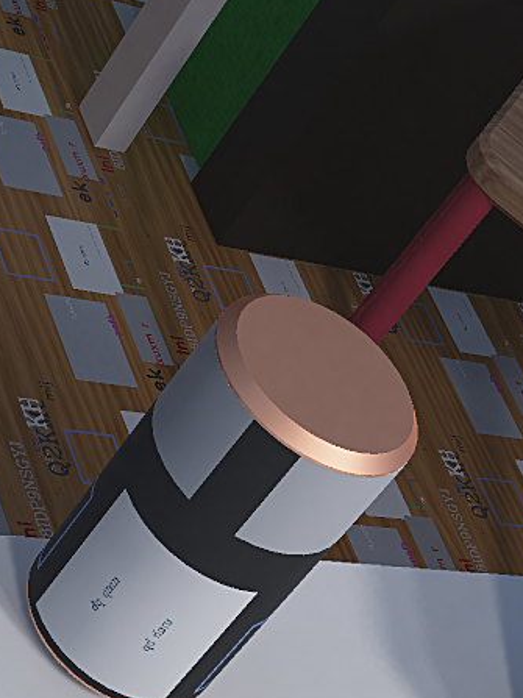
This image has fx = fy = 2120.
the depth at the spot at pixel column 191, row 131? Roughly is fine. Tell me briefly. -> Around 93 in.
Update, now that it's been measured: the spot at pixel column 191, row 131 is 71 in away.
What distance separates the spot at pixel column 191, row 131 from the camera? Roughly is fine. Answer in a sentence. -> You said it's 71 in.
